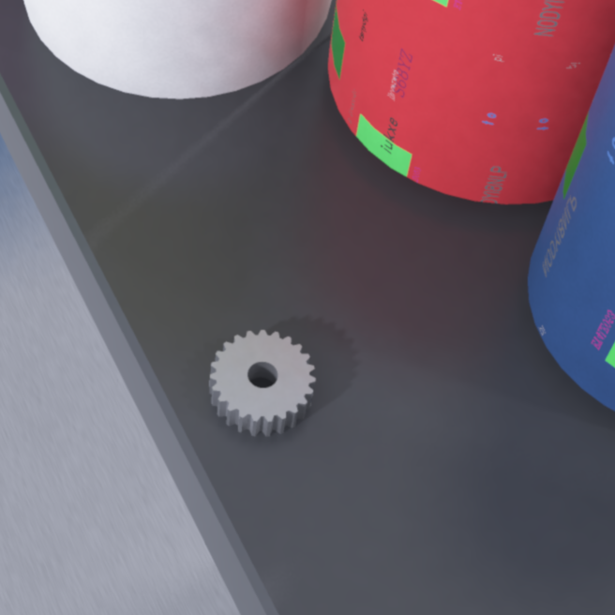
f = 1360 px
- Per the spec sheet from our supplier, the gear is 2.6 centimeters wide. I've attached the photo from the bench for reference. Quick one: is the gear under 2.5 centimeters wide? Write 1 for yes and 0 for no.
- 0
